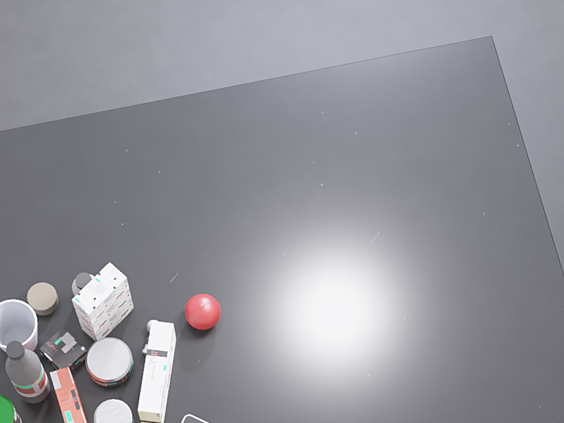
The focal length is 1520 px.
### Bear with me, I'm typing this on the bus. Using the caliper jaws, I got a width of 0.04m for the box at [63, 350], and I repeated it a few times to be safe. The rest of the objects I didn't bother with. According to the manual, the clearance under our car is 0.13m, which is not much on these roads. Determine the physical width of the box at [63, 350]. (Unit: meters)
0.04m.

